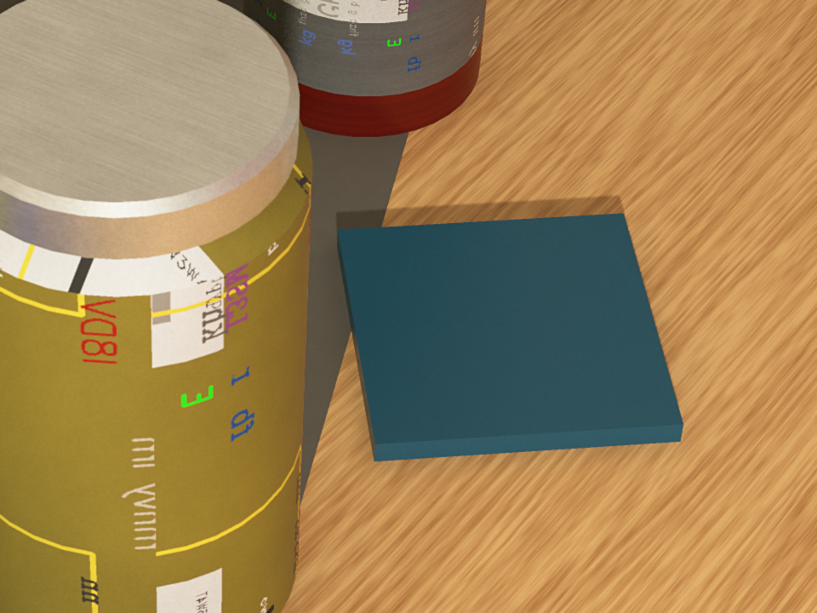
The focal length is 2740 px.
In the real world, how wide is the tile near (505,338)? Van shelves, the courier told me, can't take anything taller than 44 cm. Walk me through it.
Depth ≈ 69.8 cm
Edge pixels: (354, 345), (655, 326)
Span in pixels = sqrt((655 - 354)^2 + (345 - 326)^2) = 302 px
Actual span = depth * span in pixels / focal length = 69.8 * 302 / 2740 = 7.7 cm
